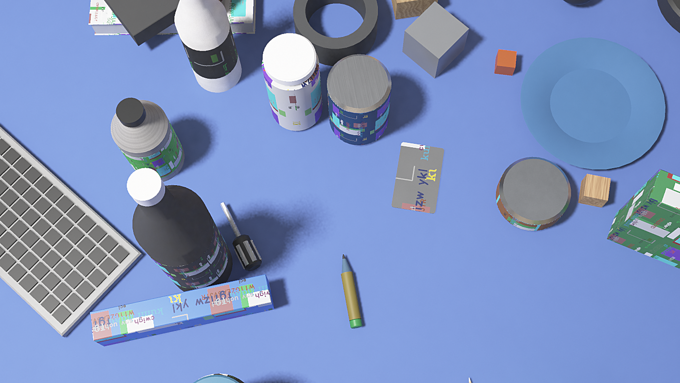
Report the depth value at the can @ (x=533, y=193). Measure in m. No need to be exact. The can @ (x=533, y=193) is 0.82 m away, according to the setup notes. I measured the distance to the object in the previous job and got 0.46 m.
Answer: 0.82 m.
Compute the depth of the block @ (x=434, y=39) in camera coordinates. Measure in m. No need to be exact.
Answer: 0.85 m.
